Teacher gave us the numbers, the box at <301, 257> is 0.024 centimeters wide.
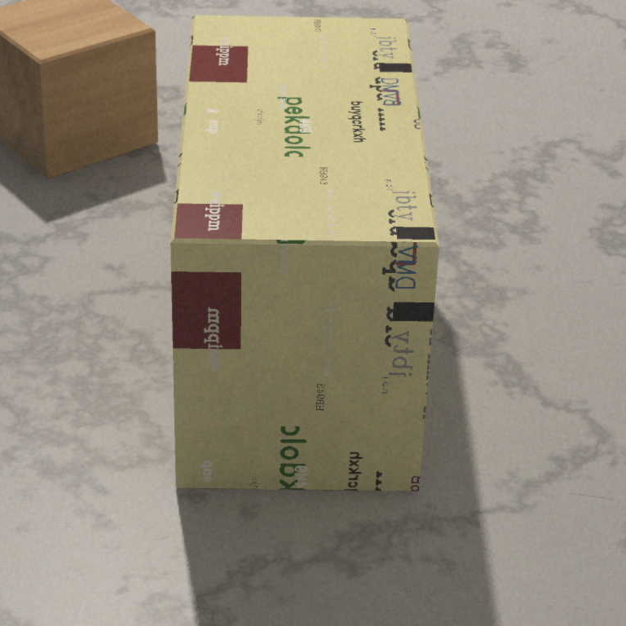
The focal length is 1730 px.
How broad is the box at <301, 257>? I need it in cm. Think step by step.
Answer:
0.024 centimeters can't be right, so I'll go by the picture.
Distance ≈ 38.8 cm
Edge pixels: (170, 251), (437, 255)
Apparent size = √((437 - 170)² + (255 - 251)²) = 267 px
Real size = distance · apparent size / focal length = 38.8 · 267 / 1730 = 6.0 cm
